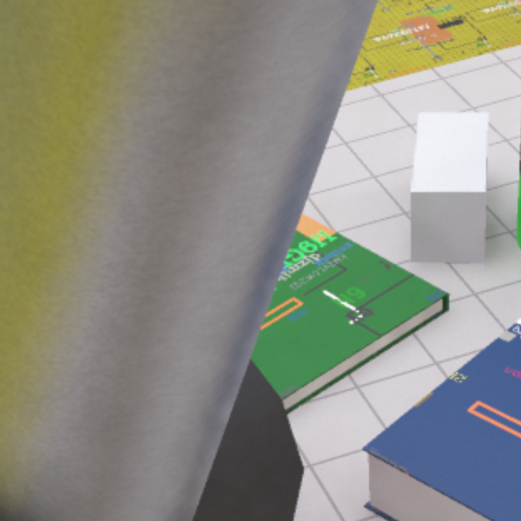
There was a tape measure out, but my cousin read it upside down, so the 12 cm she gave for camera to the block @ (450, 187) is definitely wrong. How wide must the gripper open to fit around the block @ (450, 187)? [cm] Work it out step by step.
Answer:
Distance from the camera: about 72.4 cm
Edges: (411, 185), (486, 188)
Size in pixels = sqrt((486 - 411)^2 + (188 - 185)^2) = 75 px
Focal length: about 1500 px
True size = distance from the camera * size in pixels / focal length = 72.4 * 75 / 1500 = 3.6 cm
